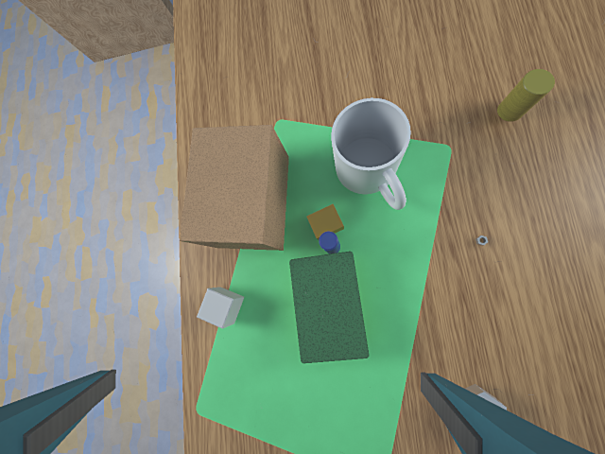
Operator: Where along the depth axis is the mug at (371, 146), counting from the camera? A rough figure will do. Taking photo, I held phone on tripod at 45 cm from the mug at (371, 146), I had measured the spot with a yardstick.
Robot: The answer is 45 cm.
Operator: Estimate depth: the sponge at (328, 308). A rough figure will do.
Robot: It's 39 cm away.
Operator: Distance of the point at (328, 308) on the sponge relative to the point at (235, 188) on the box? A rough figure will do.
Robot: Straight line: 21 cm.
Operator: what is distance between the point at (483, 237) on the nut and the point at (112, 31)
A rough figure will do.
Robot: Straight line: 218 cm.
